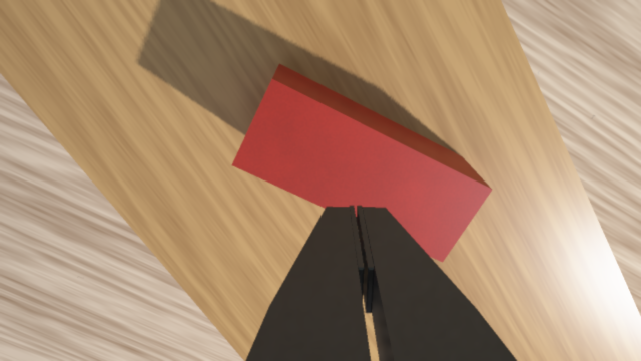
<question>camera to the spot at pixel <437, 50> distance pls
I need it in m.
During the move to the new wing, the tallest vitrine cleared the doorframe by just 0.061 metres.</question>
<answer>0.21</answer>
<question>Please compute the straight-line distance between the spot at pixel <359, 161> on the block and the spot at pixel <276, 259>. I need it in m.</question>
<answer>0.087</answer>
